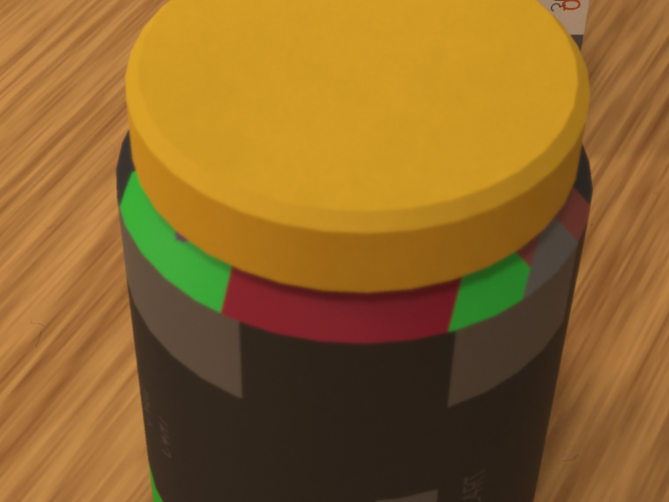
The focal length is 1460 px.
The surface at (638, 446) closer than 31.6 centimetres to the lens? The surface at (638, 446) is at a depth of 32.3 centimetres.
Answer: no
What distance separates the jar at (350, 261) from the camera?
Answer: 20.2 centimetres
